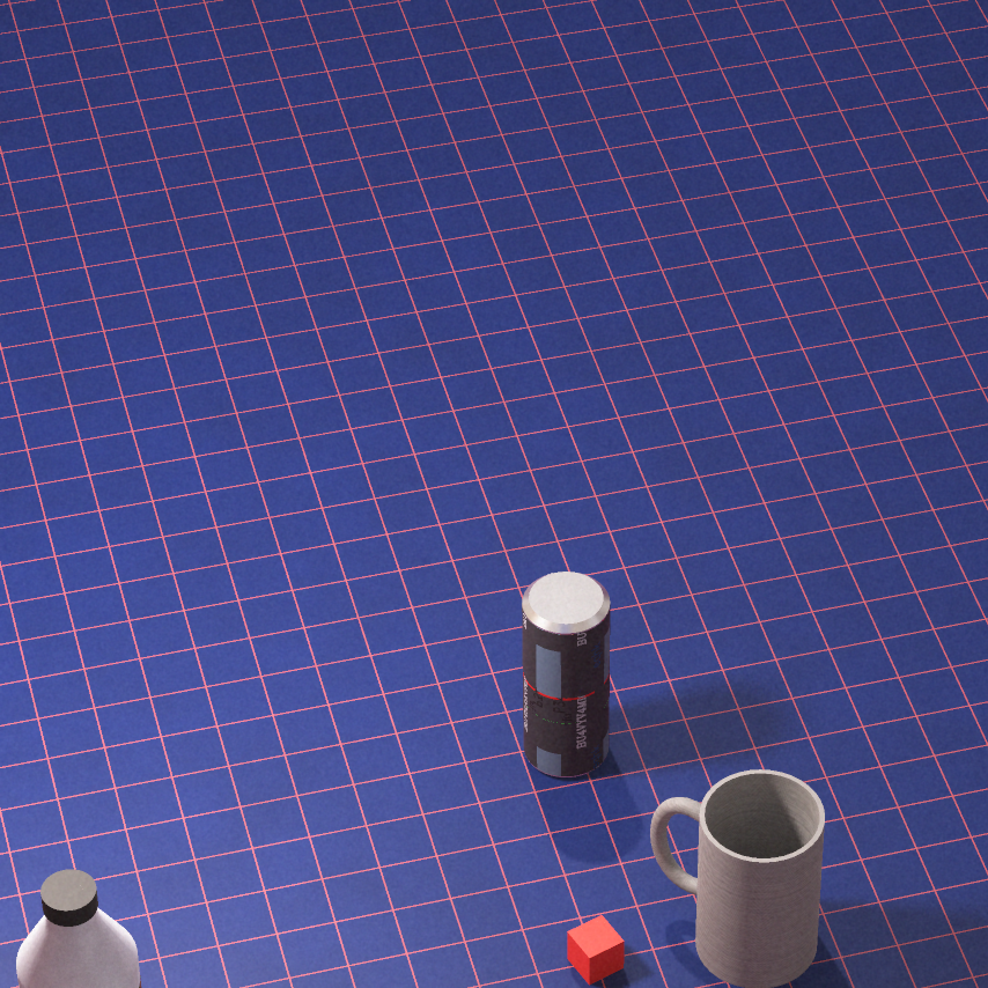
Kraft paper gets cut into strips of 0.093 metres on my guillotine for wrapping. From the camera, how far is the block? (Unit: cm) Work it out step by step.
Real span ≈ 3.3 cm
Endpoints: (570, 962), (620, 937)
Span in the image = √((620 − 570)² + (962 − 937)²) = 56 px
Focal length ≈ 4200 px
Distance = focal length × real span ÷ span in the image = 4200 × 3.3 ÷ 56 = 247.5 cm
